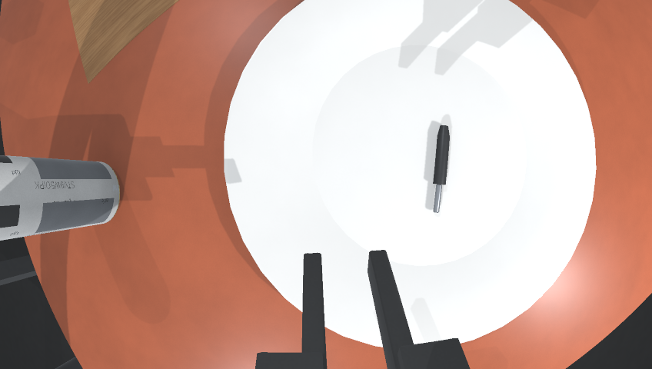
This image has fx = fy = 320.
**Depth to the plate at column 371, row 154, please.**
Around 20 centimeters

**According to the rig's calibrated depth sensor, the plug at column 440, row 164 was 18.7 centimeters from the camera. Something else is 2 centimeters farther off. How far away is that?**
20.7 centimeters

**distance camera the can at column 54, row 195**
Around 15.1 centimeters

